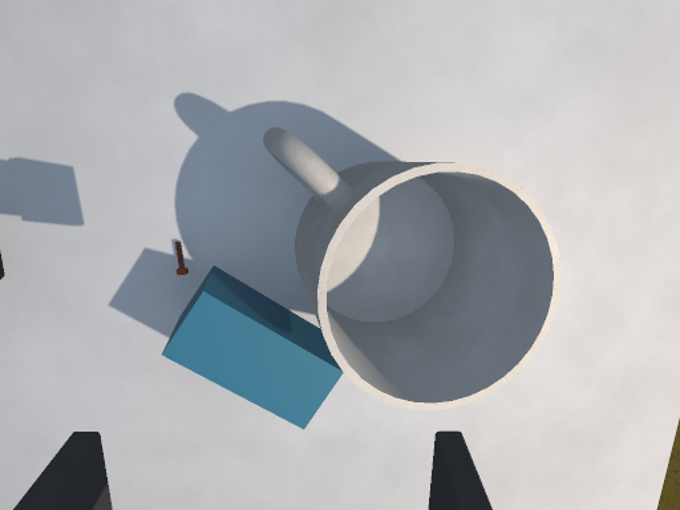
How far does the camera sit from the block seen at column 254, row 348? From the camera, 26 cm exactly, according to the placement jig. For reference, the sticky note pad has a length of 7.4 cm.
26 cm.

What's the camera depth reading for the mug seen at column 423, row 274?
33.2 cm.

